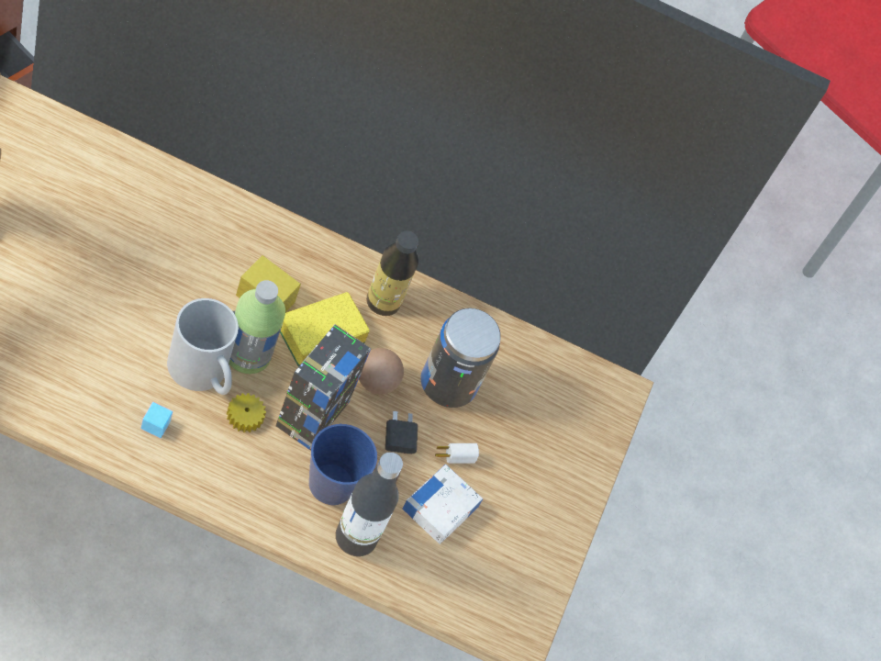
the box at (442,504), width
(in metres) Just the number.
0.09

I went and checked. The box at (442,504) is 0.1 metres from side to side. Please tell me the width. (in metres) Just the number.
0.1

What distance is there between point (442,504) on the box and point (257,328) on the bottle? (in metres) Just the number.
0.4

